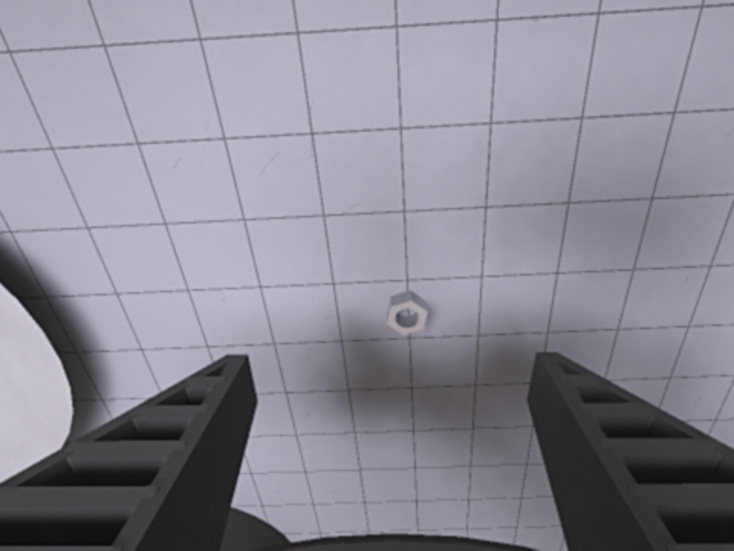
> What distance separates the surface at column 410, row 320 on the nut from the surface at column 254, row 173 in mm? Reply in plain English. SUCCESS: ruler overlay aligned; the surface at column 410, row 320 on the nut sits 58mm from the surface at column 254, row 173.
It's 58mm, as stated.
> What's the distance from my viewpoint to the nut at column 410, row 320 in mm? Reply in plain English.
It's 130mm away.
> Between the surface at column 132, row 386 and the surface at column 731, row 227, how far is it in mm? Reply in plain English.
182mm
